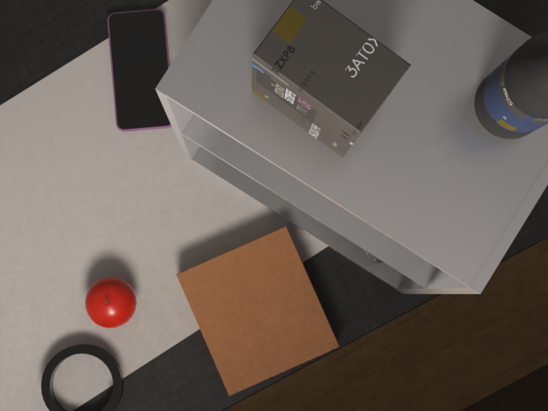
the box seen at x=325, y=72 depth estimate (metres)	0.832
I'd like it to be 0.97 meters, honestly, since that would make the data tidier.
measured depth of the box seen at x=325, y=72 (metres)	0.832
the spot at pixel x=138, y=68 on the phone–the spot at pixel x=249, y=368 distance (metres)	0.395
